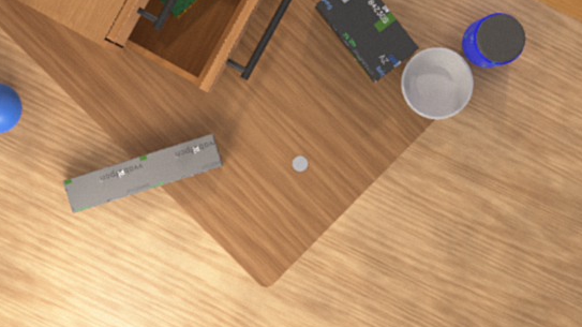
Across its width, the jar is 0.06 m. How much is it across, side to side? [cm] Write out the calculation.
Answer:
Real size = 6.0 cm (from the question)
No estimate is needed, so the answer is 6.0 cm.
